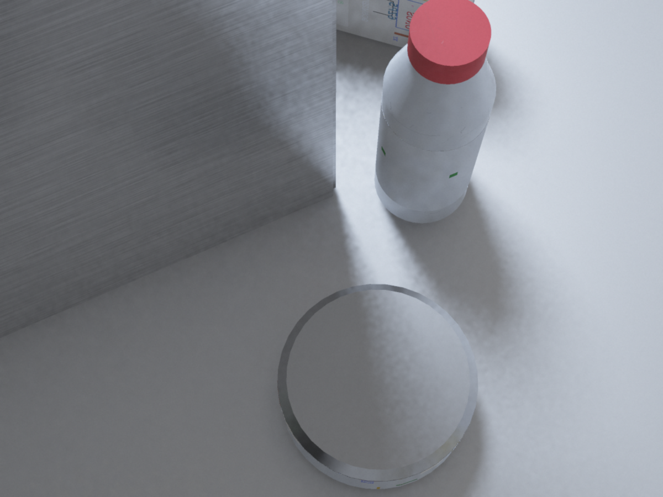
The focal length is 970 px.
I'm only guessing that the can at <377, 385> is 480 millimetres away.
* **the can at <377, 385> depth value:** 404 millimetres.
